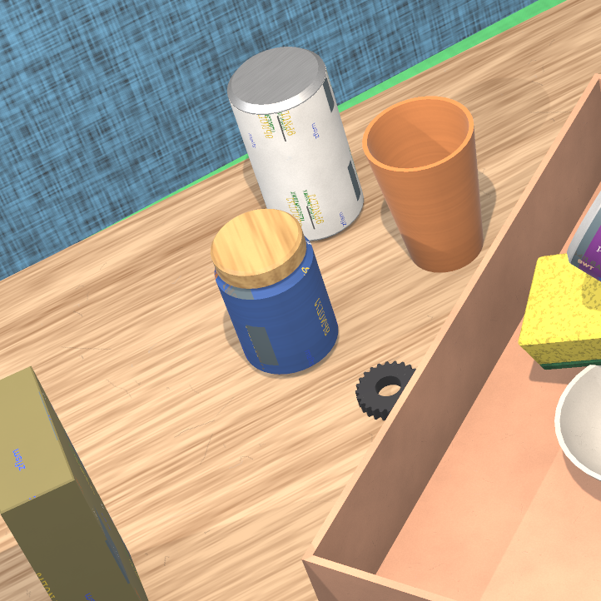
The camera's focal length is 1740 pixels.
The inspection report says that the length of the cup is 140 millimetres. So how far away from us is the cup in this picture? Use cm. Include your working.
Actual size = 14.0 cm (given)
Edge pixels: (415, 98), (429, 270)
Size in pixels = √((429 − 415)² + (270 − 98)²) = 173 px
Distance from the camera = focal length × actual size / size in pixels = 1740 × 14.0 / 173 = 140.8 cm
